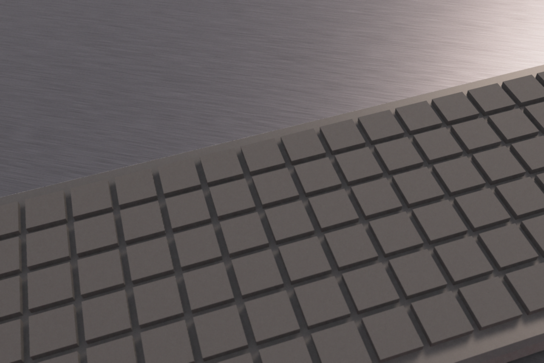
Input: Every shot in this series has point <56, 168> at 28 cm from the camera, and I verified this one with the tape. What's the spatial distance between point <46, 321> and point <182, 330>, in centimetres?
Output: In the real scene, point <46, 321> and point <182, 330> are separated by 5 cm, point to point.
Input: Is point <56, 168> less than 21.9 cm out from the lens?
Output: No
